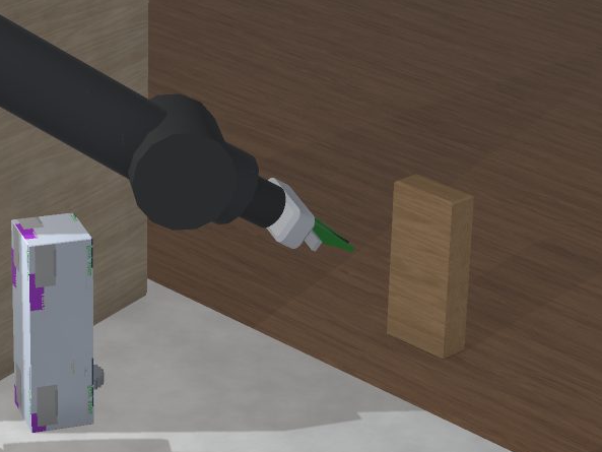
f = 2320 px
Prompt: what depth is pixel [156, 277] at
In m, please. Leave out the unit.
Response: 4.5

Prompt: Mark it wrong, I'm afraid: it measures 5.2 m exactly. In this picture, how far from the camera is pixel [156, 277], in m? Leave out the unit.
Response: 5.2

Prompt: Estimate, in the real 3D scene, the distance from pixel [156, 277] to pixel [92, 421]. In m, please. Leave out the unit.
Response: 2.5

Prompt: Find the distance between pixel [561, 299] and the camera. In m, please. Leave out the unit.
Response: 5.2

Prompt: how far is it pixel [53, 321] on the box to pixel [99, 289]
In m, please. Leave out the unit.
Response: 0.3

